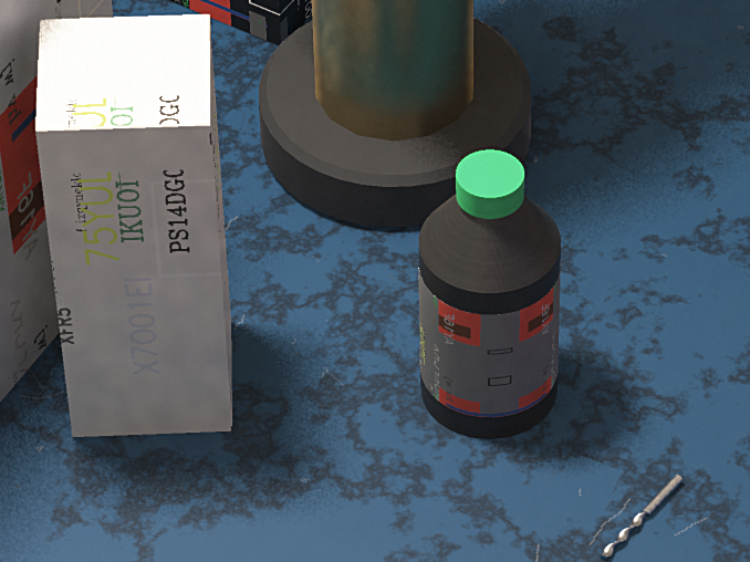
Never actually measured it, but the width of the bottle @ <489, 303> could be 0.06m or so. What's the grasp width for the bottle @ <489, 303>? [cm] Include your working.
Distance from the camera ≈ 166.0 cm
Endpoints: (419, 294), (559, 294)
Span in the image = 559 − 419 = 140 px
Focal length ≈ 3710 px
Physical span = distance from the camera × span in the image ÷ focal length = 166.0 × 140 ÷ 3710 = 6.3 cm
